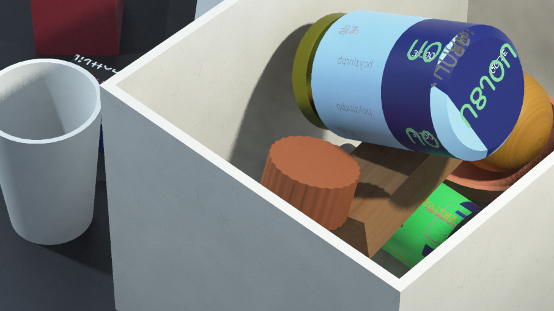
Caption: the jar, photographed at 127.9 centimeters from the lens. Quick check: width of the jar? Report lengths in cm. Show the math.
Distance from the camera ≈ 127.9 cm (given)
Edge pixels: (398, 148), (417, 16)
Apparent size = √((417 - 398)² + (148 - 16)²) = 133 px
Focal length ≈ 2200 px
Actual size = distance from the camera × apparent size / focal length = 127.9 × 133 / 2200 = 7.7 cm
